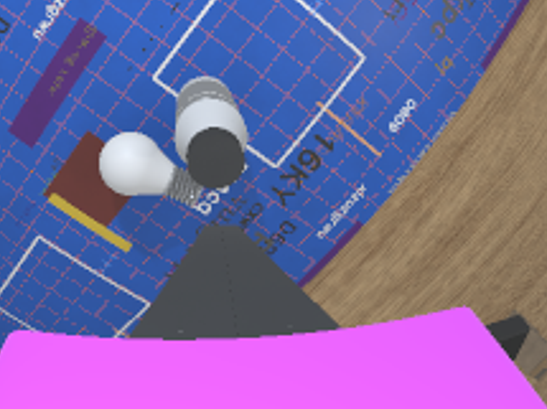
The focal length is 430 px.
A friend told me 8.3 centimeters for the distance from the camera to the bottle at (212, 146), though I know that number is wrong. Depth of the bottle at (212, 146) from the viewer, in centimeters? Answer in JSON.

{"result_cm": 21.1}

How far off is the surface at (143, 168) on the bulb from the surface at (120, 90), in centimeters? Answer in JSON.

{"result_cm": 6.8}

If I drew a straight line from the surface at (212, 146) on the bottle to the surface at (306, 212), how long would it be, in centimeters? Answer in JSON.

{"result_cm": 18.6}

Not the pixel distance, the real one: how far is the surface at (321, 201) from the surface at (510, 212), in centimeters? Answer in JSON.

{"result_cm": 169}

